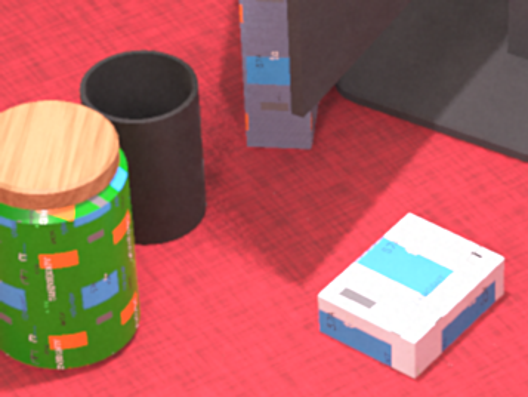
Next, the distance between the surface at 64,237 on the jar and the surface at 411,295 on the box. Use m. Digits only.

0.2

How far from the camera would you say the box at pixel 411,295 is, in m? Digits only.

1.63

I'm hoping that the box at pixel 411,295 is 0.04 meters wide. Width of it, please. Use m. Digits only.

0.09

